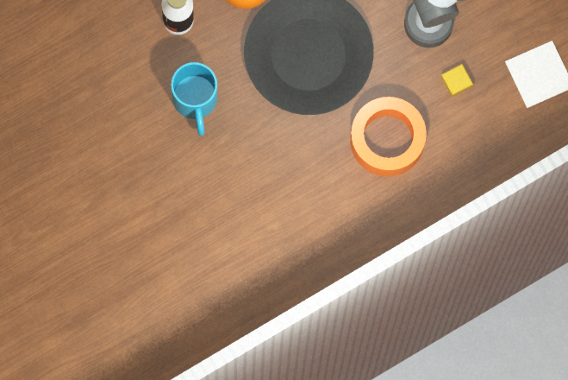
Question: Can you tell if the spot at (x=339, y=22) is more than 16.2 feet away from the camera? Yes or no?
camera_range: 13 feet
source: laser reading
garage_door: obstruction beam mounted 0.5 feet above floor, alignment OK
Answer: No.

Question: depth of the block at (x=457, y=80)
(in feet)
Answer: 12.9 feet.

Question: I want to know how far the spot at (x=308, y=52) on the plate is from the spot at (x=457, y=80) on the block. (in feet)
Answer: 0.6 feet.

